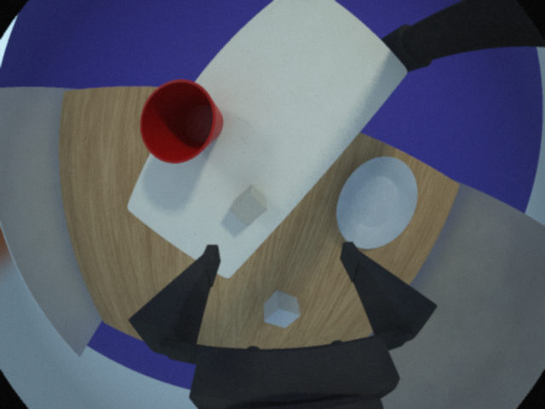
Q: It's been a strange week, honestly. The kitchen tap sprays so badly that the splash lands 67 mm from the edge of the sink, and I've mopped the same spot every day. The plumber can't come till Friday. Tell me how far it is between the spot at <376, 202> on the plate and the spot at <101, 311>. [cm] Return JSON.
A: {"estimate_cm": 90.4}
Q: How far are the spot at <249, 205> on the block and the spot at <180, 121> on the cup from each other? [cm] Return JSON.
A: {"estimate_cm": 16.3}
